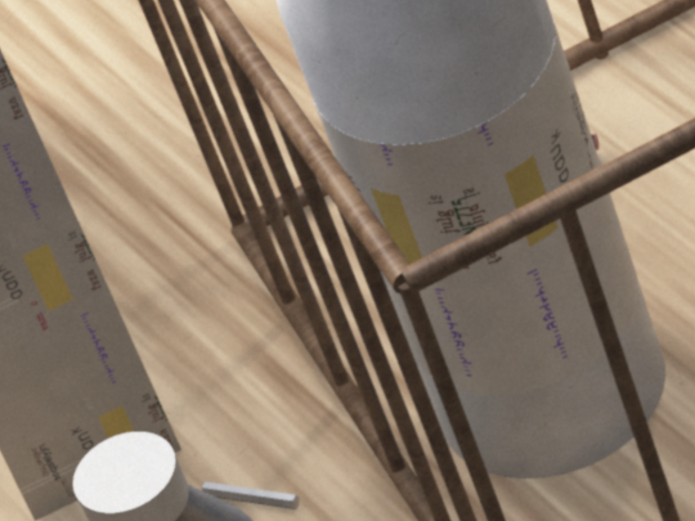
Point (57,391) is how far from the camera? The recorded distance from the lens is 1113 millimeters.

1113 millimeters

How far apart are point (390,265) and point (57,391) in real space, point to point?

227 millimeters

